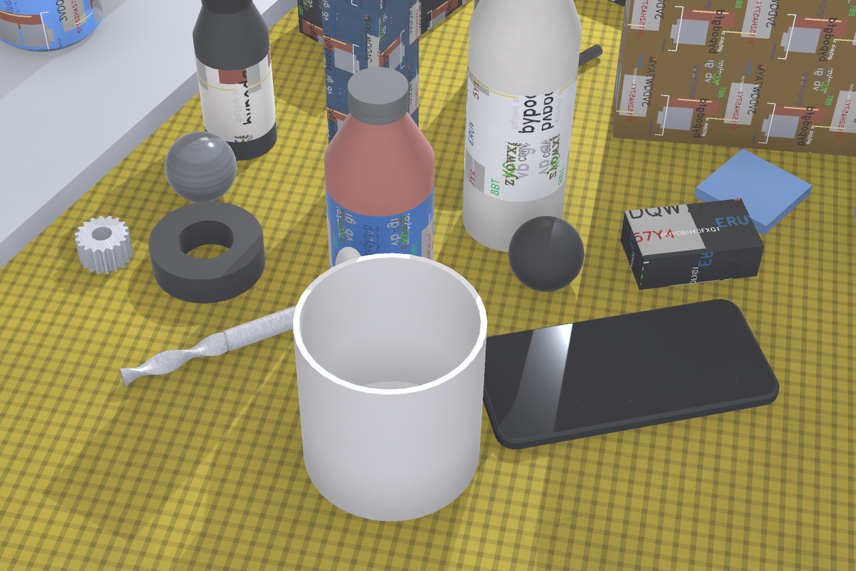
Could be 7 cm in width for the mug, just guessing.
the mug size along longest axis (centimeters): 13
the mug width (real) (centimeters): 9
